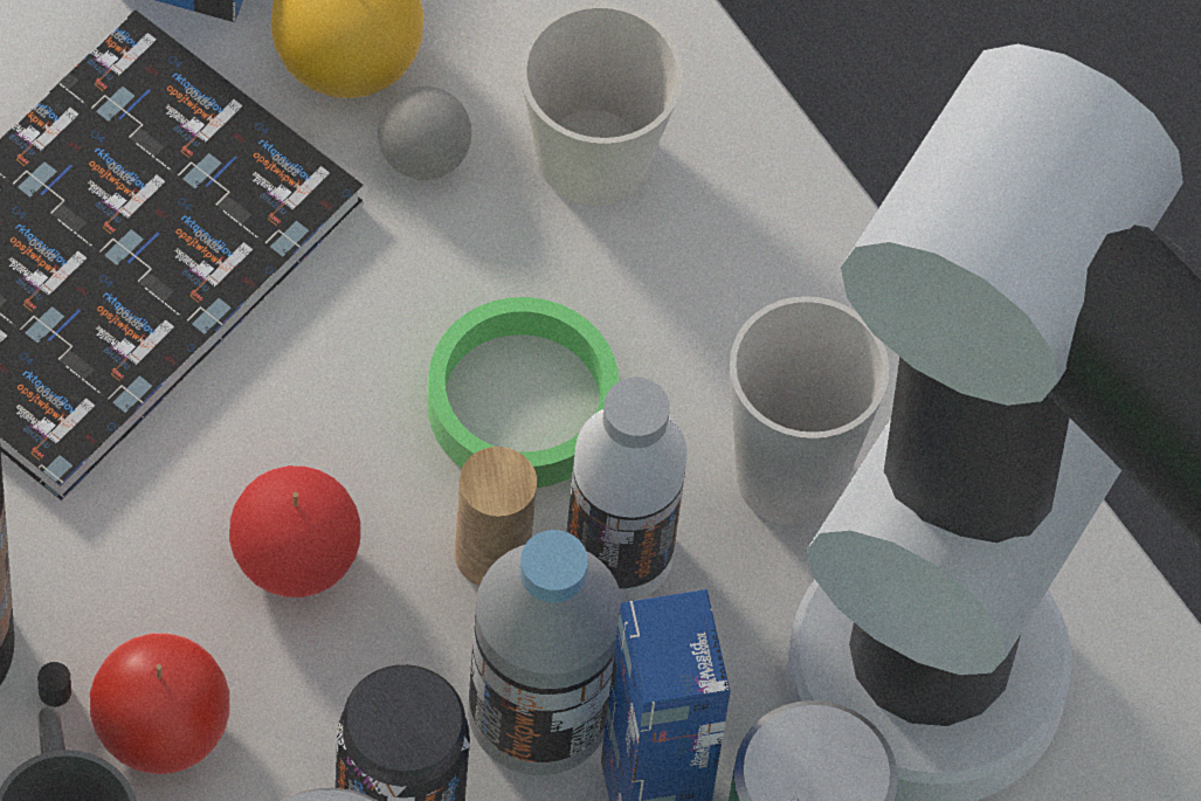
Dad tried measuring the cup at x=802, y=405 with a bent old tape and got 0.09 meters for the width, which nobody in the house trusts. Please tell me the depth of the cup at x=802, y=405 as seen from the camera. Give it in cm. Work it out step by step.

Real size: about 6.7 cm
Endpoints: (732, 410), (876, 410)
Apparent size = 876 - 732 = 144 px
Focal length: about 6250 px
Depth = focal length * real size / apparent size = 6250 * 6.7 / 144 = 290.8 cm
